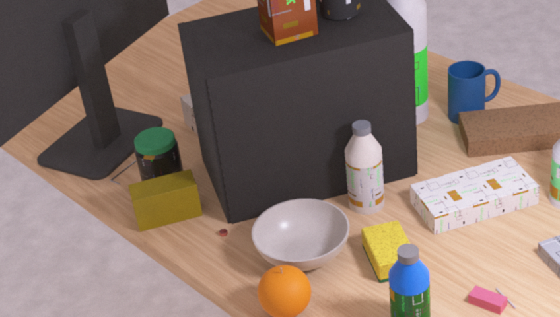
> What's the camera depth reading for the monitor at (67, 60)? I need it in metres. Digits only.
1.74
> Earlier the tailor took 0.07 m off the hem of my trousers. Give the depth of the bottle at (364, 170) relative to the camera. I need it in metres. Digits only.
1.56
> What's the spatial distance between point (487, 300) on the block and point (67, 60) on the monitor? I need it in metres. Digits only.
0.86
